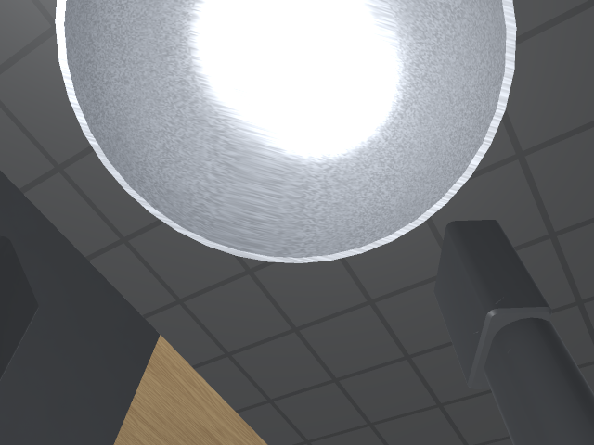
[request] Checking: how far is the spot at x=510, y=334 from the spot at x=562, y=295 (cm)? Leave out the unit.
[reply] 24.1
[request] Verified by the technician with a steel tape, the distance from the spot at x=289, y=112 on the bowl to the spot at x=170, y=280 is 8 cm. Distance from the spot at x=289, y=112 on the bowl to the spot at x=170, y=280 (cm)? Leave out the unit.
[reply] 8
